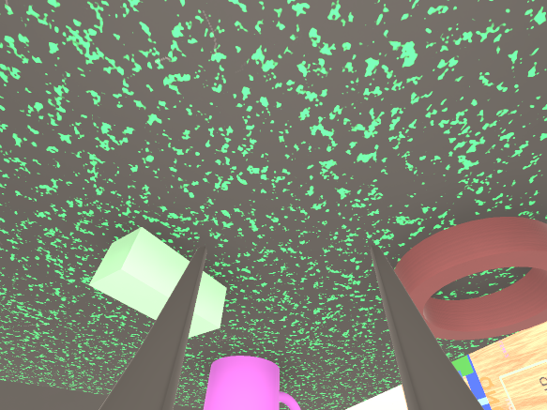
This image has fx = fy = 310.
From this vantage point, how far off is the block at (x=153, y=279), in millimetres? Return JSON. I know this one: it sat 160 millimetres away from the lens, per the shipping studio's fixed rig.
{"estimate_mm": 160}

